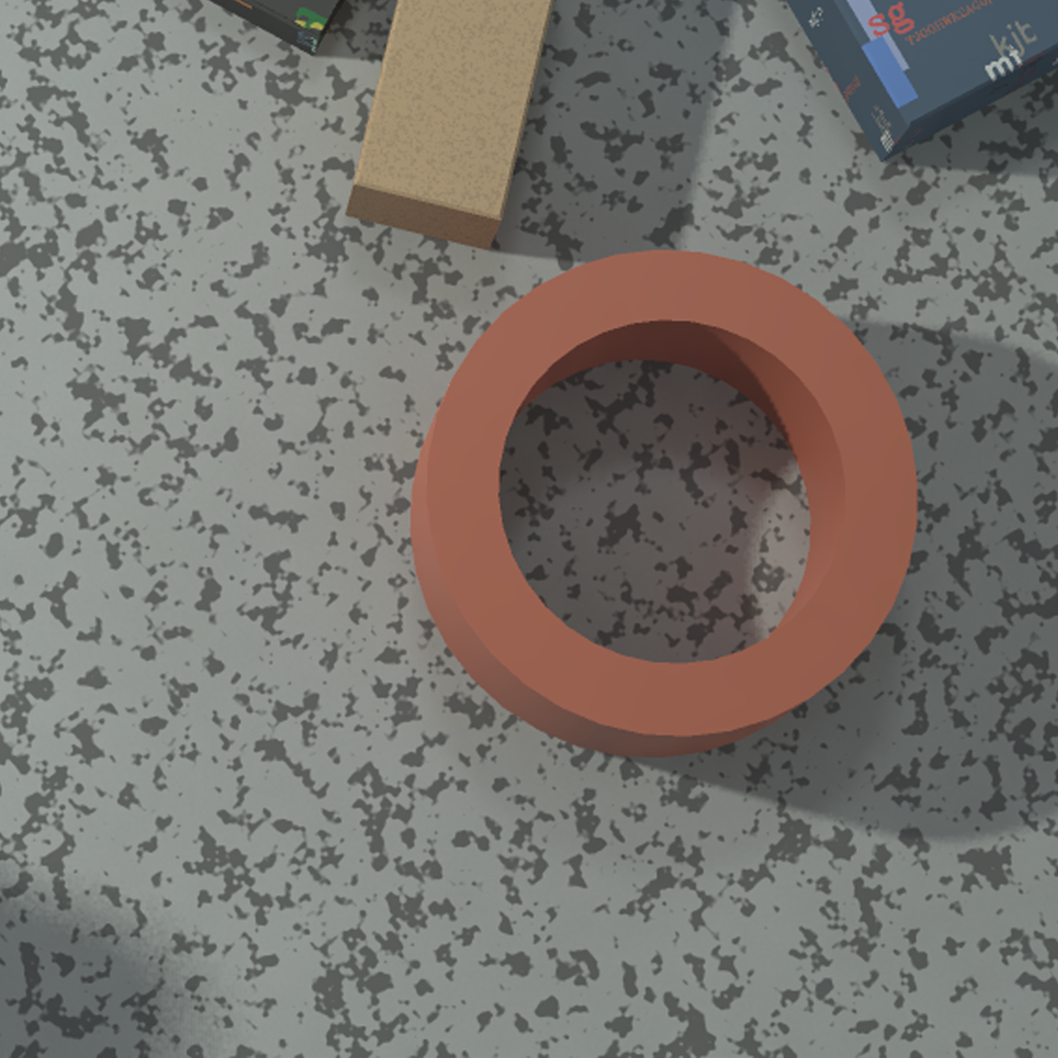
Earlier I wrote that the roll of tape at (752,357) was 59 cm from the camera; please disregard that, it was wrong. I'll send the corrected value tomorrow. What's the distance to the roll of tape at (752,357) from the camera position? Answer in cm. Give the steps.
Actual size: about 11.3 cm
Edge pixels: (454, 656), (865, 348)
Size in the image = sqrt((865 - 454)^2 + (656 - 348)^2) = 514 px
Focal length: about 4610 px
Depth = focal length * actual size / size in the image = 4610 * 11.3 / 514 = 101.3 cm
